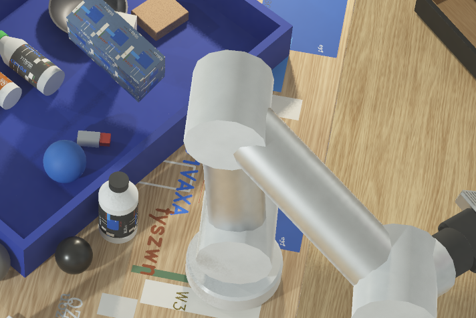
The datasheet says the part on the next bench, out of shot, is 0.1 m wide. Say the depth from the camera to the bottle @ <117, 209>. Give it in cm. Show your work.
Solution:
Physical span ≈ 5.9 cm
Opposite edges: (98, 207), (138, 207)
Span in the image = 138 - 98 = 40 px
Focal length ≈ 1920 px
Distance from the camera = focal length × physical span / span in the image = 1920 × 5.9 / 40 = 283.2 cm
